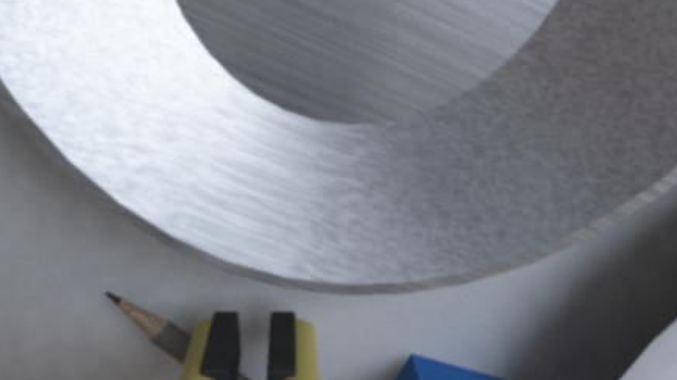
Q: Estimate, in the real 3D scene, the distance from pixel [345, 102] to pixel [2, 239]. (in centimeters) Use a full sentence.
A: The vector from pixel [345, 102] to pixel [2, 239] has a length of 10.6 centimetres.
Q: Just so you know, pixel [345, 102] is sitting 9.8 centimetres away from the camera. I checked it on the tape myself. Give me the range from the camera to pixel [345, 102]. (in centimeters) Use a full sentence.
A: The depth of pixel [345, 102] is 9.8 centimetres.
